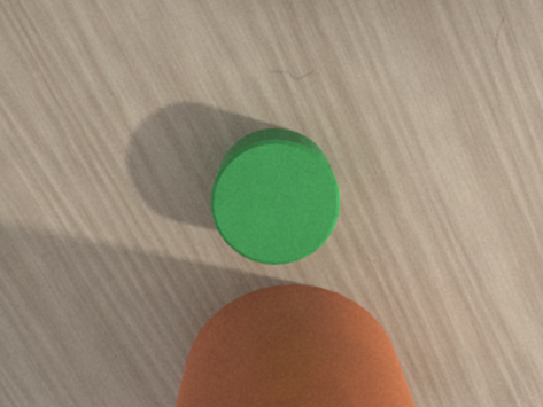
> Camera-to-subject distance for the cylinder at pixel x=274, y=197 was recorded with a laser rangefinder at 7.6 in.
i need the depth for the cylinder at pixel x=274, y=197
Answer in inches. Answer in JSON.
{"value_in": 7.6}
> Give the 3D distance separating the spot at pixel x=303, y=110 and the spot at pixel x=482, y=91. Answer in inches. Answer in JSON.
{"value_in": 2}
